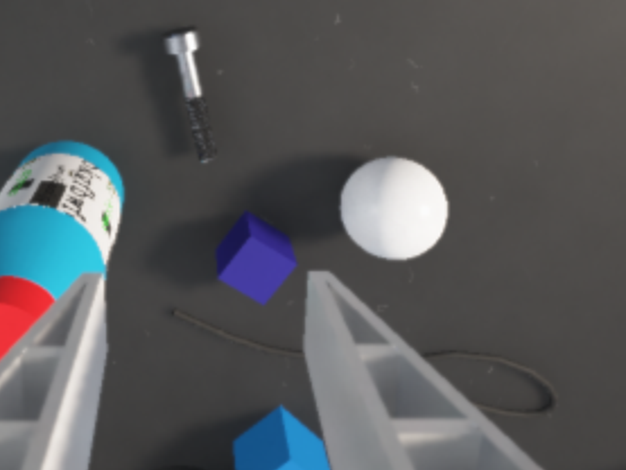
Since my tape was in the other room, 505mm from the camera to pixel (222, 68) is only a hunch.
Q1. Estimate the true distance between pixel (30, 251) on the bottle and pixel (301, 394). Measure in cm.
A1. 17.9 cm.

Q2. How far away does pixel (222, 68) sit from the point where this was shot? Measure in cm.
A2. 23.5 cm.

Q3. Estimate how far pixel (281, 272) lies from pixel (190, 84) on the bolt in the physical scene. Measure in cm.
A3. 8.5 cm.

